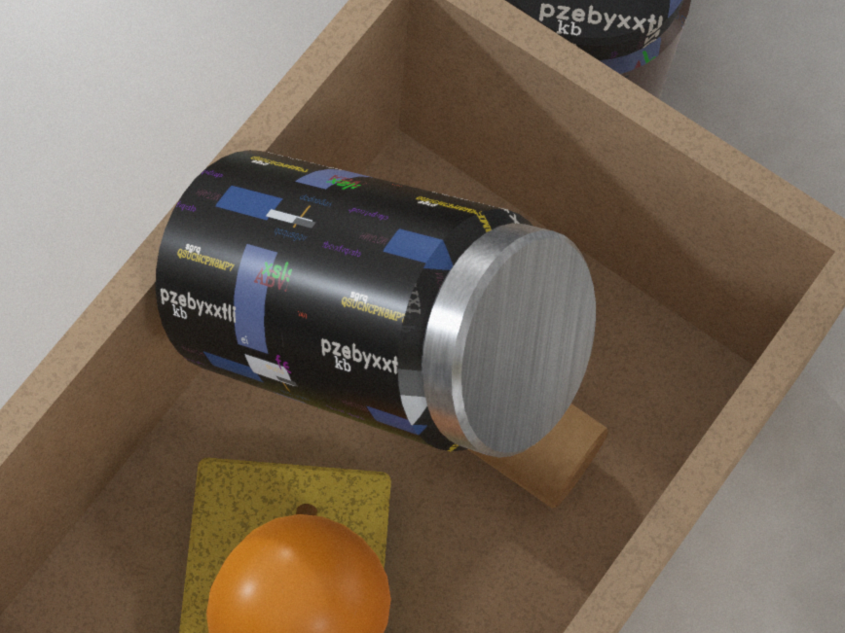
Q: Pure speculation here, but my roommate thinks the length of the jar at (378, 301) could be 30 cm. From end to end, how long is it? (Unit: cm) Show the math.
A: Depth ≈ 64.3 cm
Edges: (165, 227), (586, 367)
Size in the image = √((586 - 165)² + (367 - 227)²) = 444 px
Focal length ≈ 2030 px
Real size = depth · size in the image / focal length = 64.3 · 444 / 2030 = 14.1 cm
